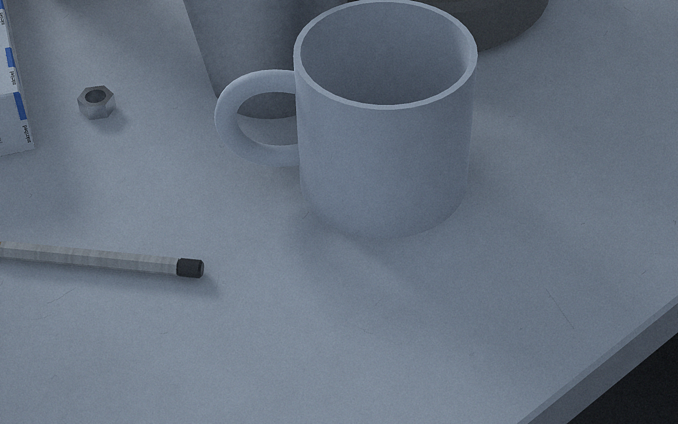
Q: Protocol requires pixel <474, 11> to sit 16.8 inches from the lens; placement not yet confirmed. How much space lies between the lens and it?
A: ~23.5 inches
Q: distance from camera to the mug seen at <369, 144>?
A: ~19.1 inches
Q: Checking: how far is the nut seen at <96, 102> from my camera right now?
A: ~23.4 inches
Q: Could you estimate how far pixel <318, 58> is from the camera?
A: ~20.8 inches
